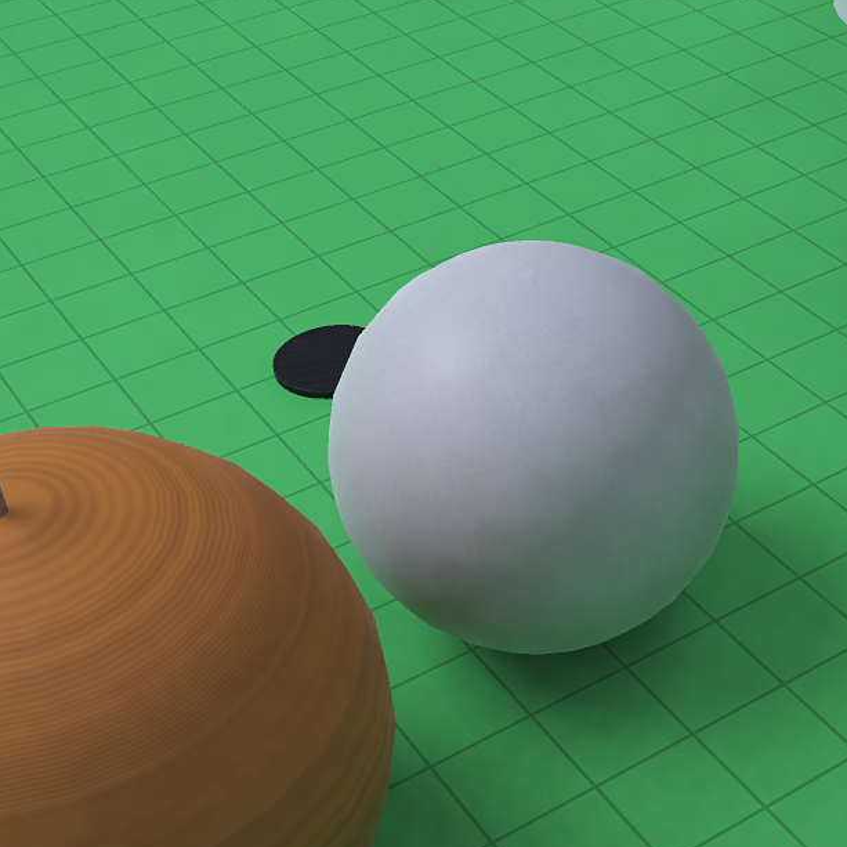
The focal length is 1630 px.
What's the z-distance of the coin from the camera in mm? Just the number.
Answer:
343
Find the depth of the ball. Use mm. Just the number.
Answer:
234
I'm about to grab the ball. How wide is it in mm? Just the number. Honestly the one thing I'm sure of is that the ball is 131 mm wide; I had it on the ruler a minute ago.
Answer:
131
